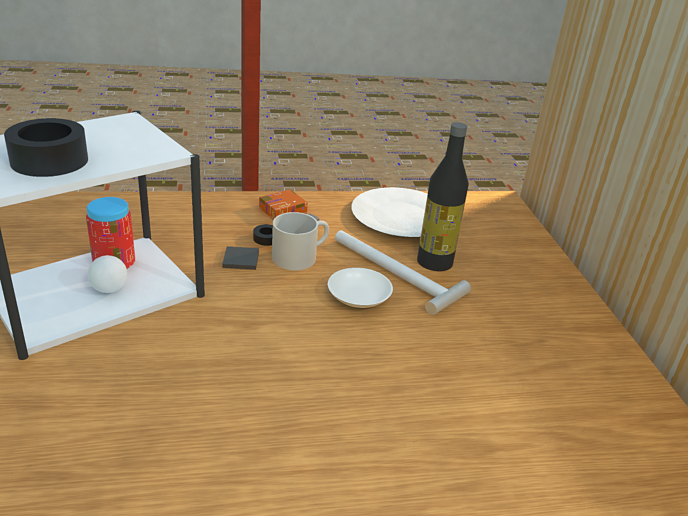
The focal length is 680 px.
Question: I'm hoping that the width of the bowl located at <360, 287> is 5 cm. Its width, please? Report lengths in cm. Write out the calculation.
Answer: Depth ≈ 128.6 cm
Edges: (328, 287), (392, 287)
Apparent span = 392 − 328 = 64 px
True span = depth × apparent span ÷ focal length = 128.6 × 64 ÷ 680 = 12.1 cm
